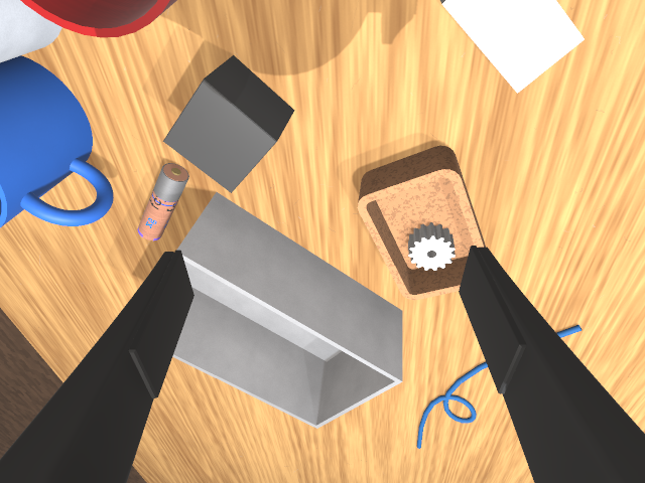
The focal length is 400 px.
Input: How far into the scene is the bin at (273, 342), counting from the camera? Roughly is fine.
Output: 37 centimeters
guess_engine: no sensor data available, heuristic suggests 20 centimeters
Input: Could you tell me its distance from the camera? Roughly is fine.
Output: 37 centimeters
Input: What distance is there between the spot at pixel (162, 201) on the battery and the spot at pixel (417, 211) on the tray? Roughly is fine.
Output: 18 centimeters
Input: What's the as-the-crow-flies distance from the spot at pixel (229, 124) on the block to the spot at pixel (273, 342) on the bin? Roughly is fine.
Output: 23 centimeters
